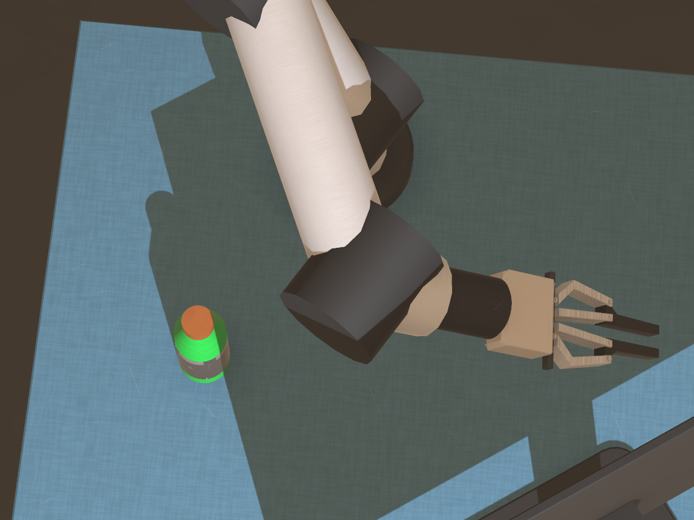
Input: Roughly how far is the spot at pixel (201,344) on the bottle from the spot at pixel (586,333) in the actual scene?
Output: The distance is about 0.36 meters.
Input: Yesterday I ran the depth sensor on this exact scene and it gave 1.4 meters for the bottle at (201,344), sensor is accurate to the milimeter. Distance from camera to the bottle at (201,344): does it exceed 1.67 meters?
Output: No
